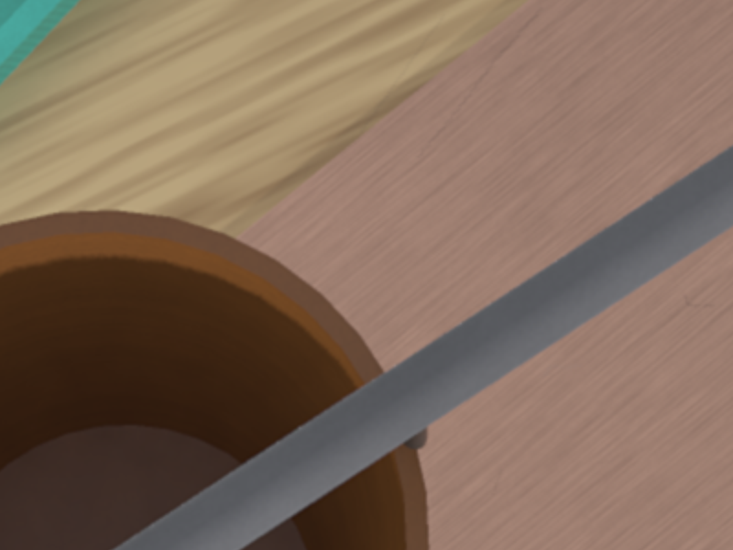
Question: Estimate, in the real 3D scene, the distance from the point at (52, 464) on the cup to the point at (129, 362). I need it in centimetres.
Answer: 3.2

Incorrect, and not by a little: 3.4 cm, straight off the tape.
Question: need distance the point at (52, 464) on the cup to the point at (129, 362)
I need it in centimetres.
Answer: 3.4

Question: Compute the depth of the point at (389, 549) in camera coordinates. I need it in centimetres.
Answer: 107.7

